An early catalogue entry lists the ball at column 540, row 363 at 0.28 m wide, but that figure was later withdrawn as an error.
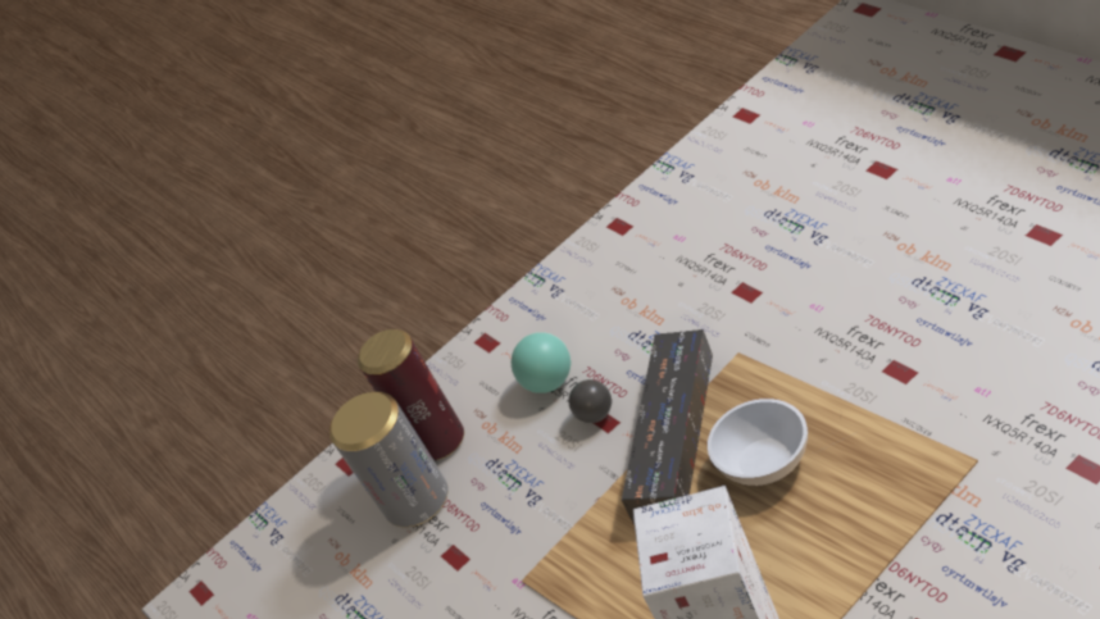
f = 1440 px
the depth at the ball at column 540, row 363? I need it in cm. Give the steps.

Physical size ≈ 5.5 cm
Endpoints: (515, 350), (567, 376)
Apparent size = √((567 - 515)² + (376 - 350)²) = 58 px
Depth = focal length × physical size / apparent size = 1440 × 5.5 / 58 = 136.6 cm
